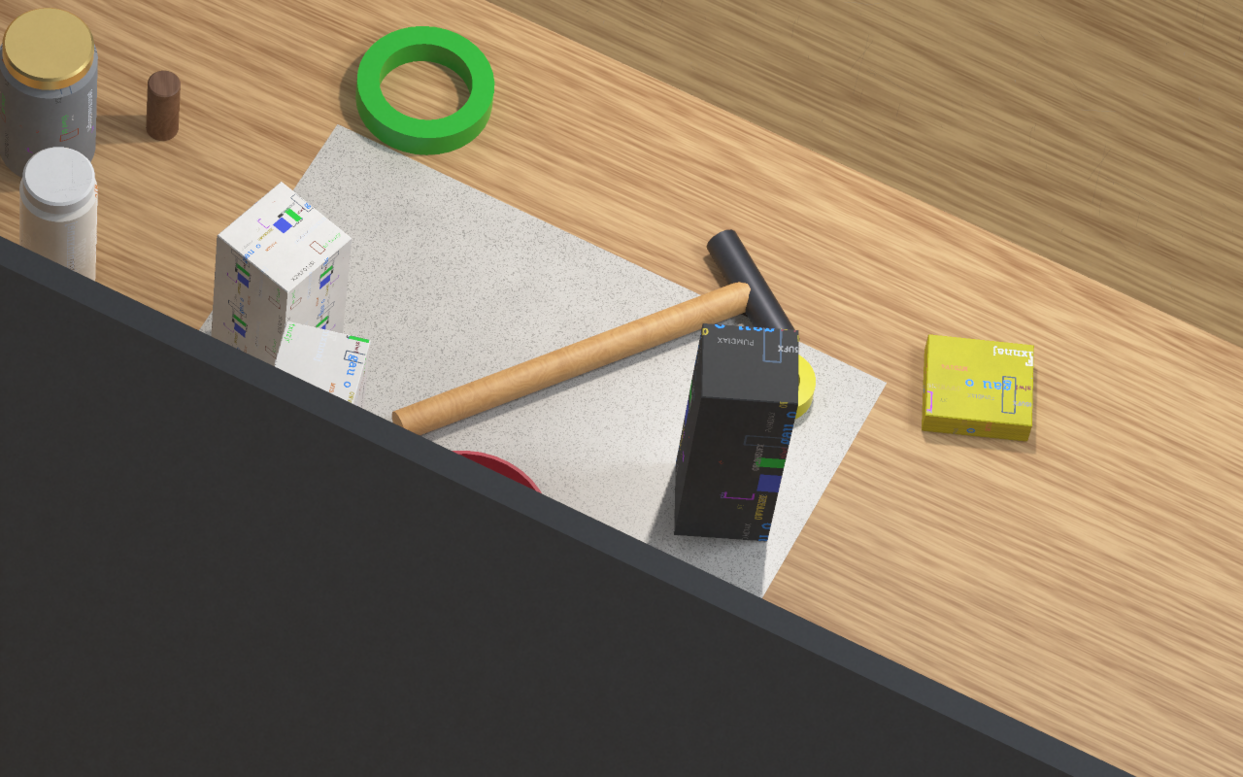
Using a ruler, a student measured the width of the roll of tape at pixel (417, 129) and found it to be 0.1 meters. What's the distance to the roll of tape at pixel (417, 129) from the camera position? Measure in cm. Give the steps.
Real size ≈ 10.0 cm (from the question)
Edge pixels: (356, 84), (493, 96)
Size in the image = √((493 - 356)² + (96 - 84)²) = 138 px
Focal length ≈ 5530 px
Depth = focal length · real size / size in the image = 5530 · 10.0 / 138 = 400.7 cm
